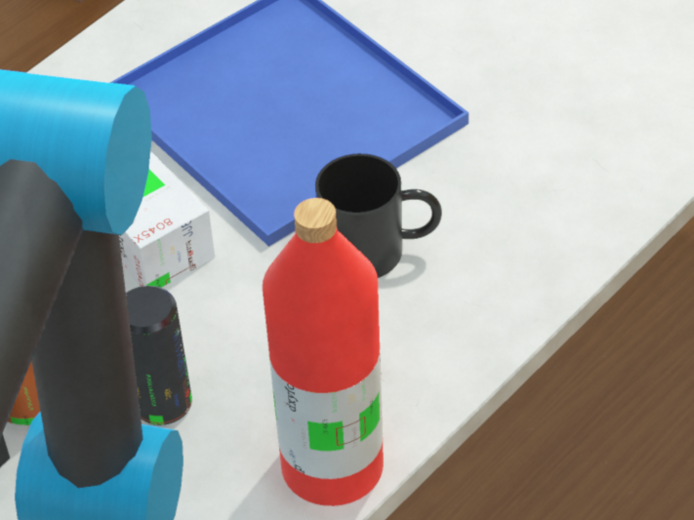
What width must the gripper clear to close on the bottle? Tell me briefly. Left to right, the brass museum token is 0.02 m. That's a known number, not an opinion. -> Close to 0.08 m.
